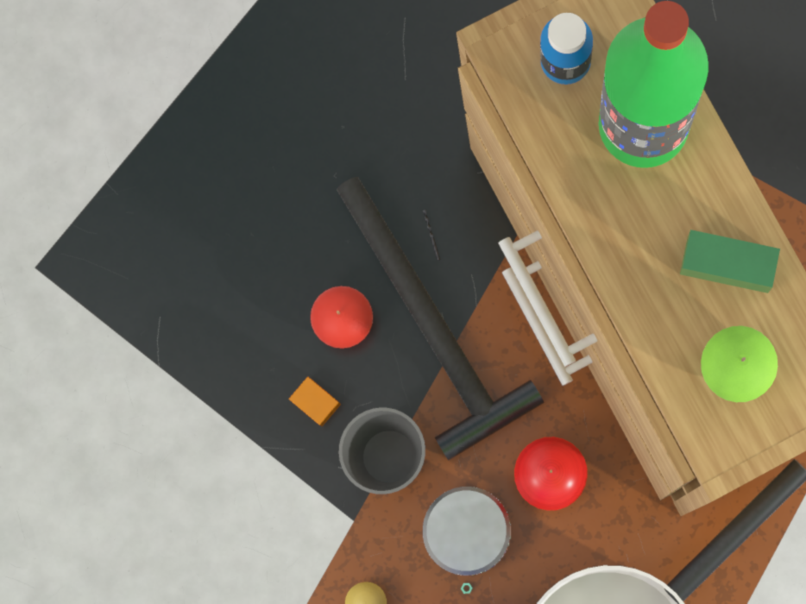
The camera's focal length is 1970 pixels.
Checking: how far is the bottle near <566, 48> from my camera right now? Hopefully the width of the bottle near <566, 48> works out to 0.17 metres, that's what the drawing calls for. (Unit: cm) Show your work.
True span ≈ 4.2 cm
Opposite edges: (540, 48), (592, 48)
Span in the image = 592 − 540 = 52 px
Distance from the camera = focal length × true span / span in the image = 1970 × 4.2 / 52 = 159.1 cm
